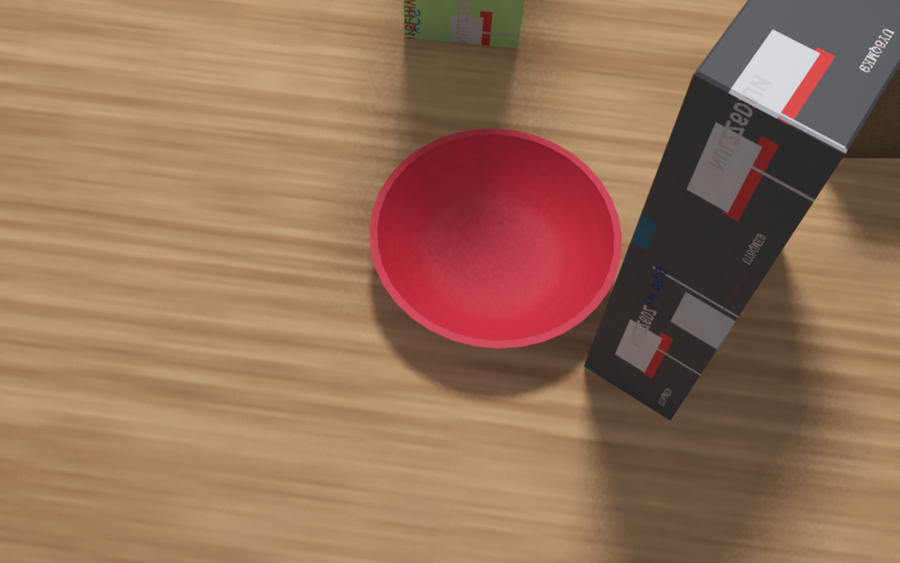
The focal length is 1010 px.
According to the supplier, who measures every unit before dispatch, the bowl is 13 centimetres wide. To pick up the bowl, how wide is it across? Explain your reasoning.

True span = 13.0 cm (as stated)
There's nothing to calculate: the width is 13.0 cm.
